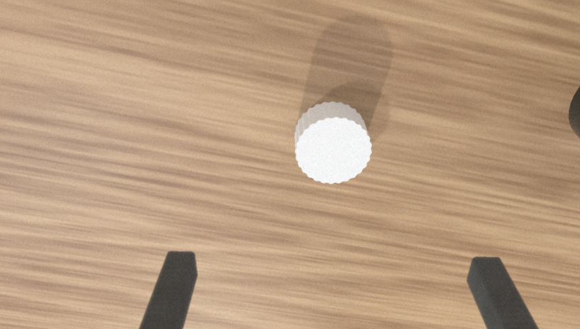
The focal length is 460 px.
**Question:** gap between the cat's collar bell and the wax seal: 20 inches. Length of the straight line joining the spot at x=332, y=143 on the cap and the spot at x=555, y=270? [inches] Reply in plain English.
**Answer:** The 3D distance between the spot at x=332, y=143 on the cap and the spot at x=555, y=270 comes to 7 inches.

